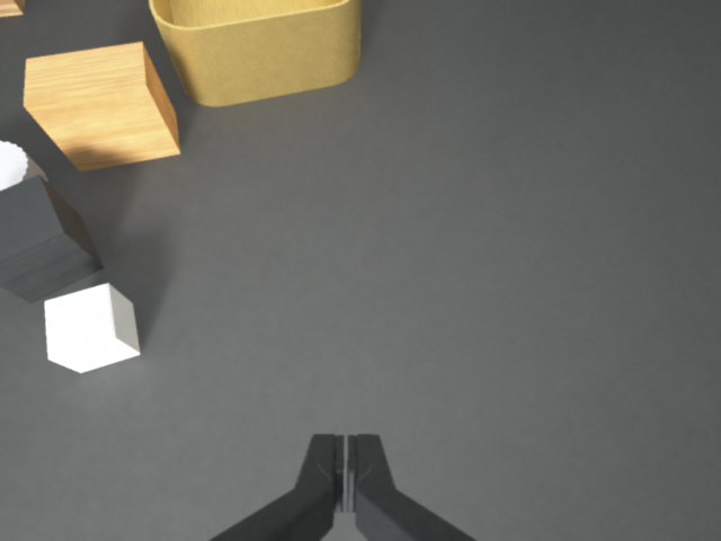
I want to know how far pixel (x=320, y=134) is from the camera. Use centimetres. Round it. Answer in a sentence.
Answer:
Along the camera's viewing axis, pixel (x=320, y=134) is 29 centimeters out.
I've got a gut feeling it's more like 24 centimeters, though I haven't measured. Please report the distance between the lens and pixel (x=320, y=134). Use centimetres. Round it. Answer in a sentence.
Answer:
Pixel (x=320, y=134) is at a depth of 29 centimeters.
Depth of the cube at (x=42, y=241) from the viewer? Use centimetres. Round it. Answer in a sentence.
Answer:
The camera sees the cube at (x=42, y=241) at a depth of 21 centimeters.
